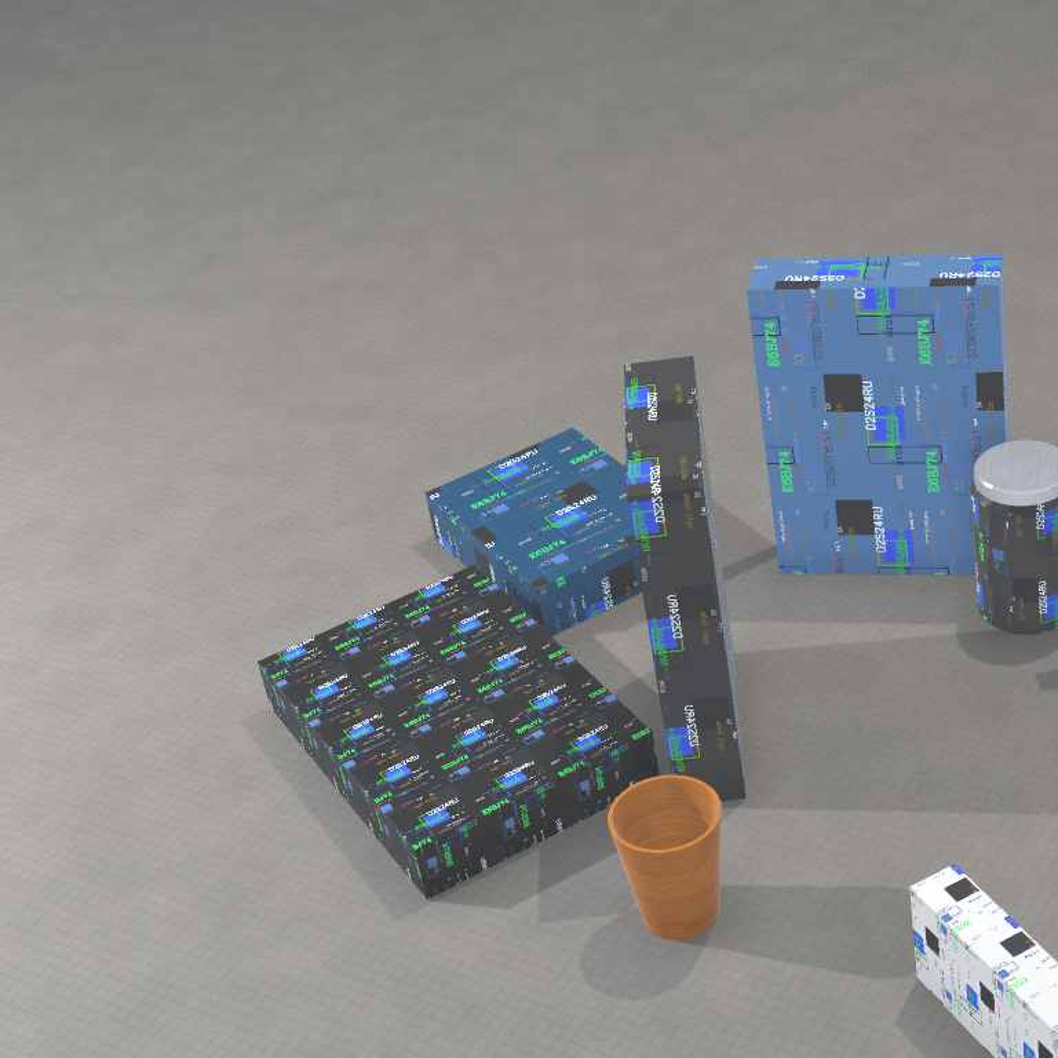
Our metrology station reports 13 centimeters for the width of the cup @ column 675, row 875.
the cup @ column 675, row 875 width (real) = 13 centimeters
